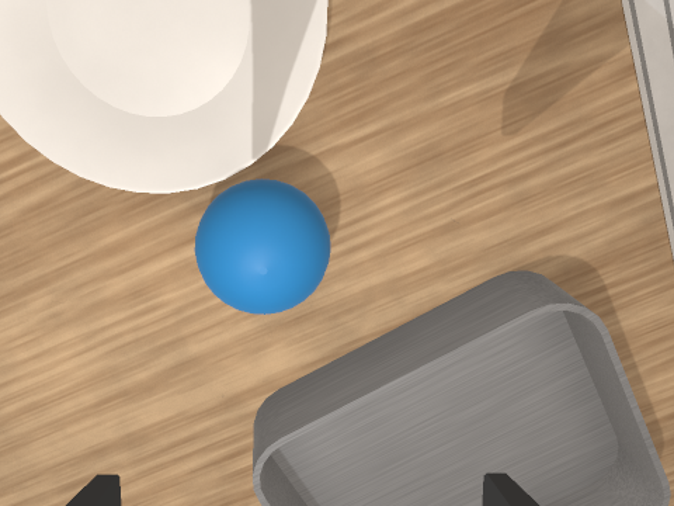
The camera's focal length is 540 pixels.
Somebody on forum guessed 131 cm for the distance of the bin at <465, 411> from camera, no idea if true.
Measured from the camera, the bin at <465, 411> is 39 cm away.
